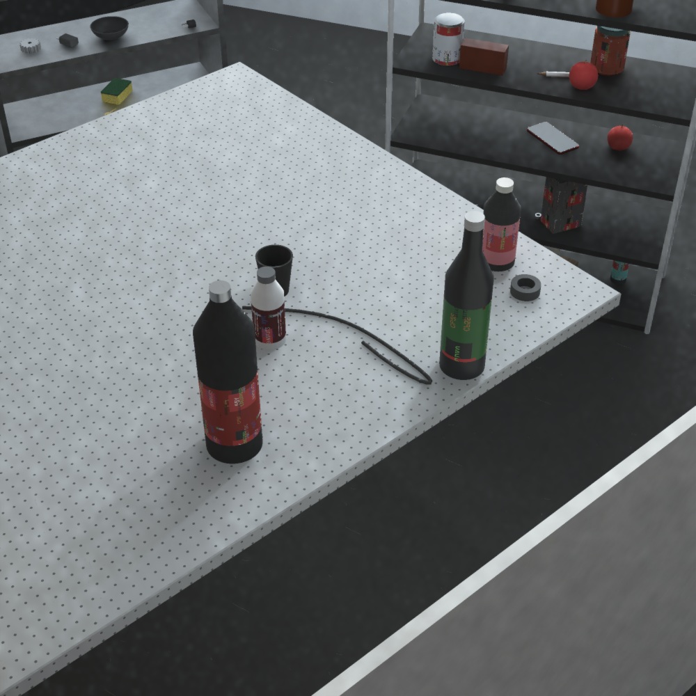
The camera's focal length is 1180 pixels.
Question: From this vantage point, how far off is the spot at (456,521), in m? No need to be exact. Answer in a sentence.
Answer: The camera sees the spot at (456,521) at a depth of 2.7 meters.

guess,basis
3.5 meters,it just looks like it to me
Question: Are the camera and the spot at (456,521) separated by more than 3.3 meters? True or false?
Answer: false

